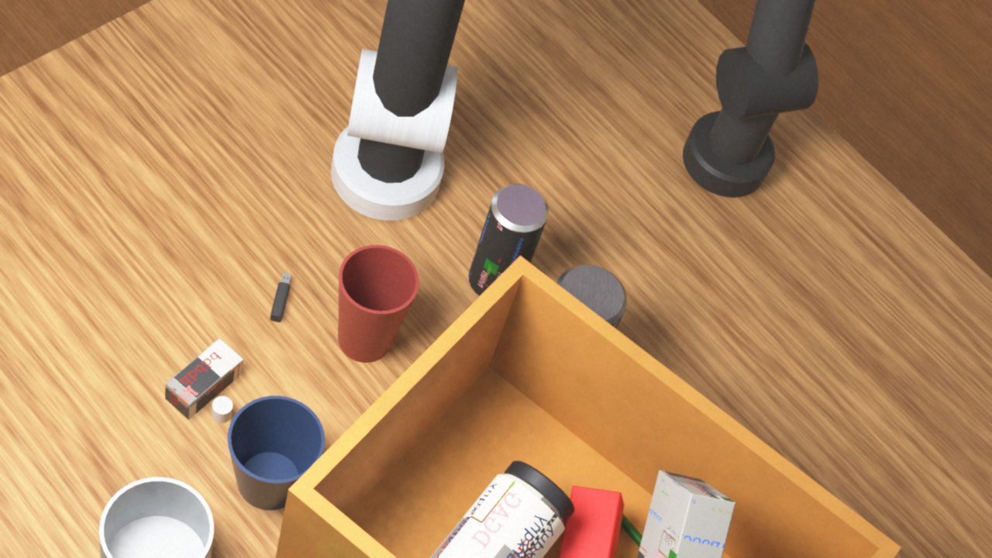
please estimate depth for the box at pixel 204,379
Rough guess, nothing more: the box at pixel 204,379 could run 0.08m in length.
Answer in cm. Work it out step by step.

Physical span ≈ 7.2 cm
Opposite edges: (173, 405), (234, 352)
Span in the image = √((234 − 173)² + (405 − 352)²) = 81 px
Focal length ≈ 1700 px
Distance = focal length × physical span ÷ span in the image = 1700 × 7.2 ÷ 81 = 151.1 cm
